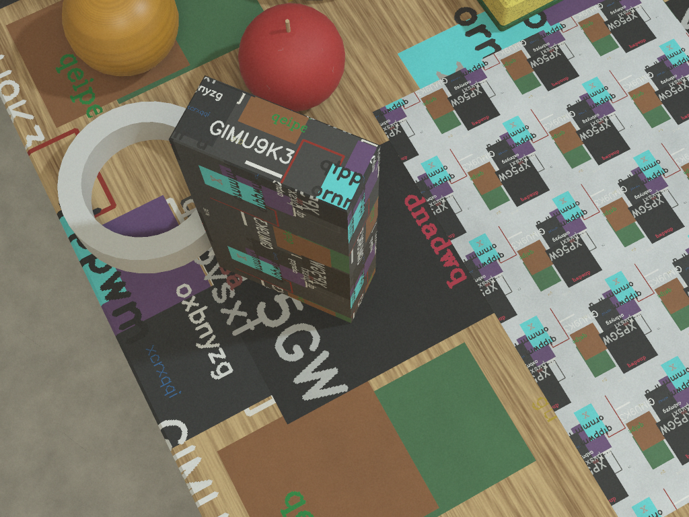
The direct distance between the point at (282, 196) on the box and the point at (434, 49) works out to 10 inches.
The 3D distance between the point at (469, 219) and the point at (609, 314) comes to 4 inches.
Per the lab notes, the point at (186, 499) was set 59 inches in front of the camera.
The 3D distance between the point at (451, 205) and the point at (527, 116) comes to 3 inches.
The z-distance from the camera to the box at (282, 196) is 18 inches.
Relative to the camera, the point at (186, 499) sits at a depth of 59 inches.
